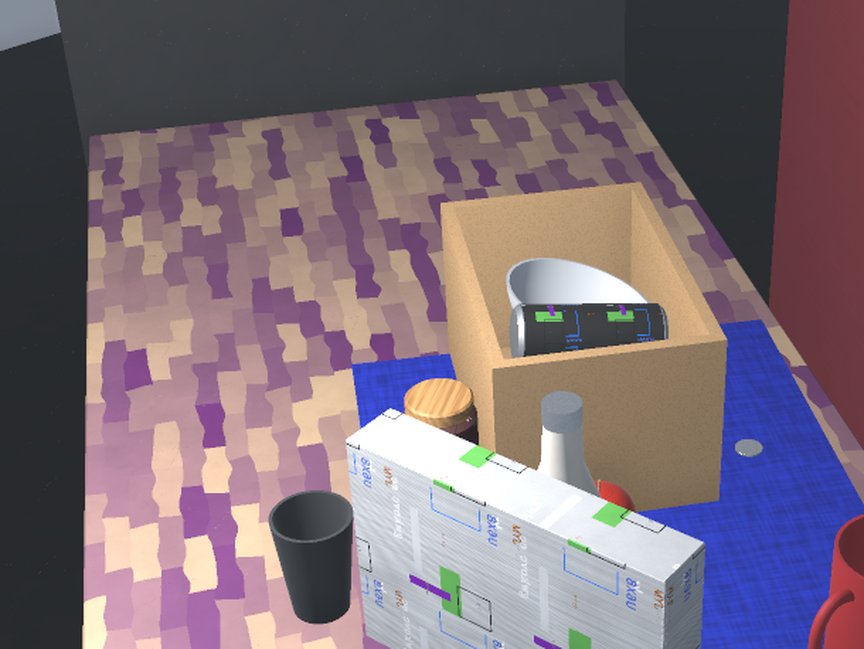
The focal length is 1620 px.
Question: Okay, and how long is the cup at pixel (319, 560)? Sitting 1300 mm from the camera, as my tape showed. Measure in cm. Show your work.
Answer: Depth ≈ 130.0 cm, as given
Edges: (310, 491), (310, 622)
Span in the image = 622 - 491 = 131 px
Physical span = depth · span in the image / focal length = 130.0 · 131 / 1620 = 10.5 cm
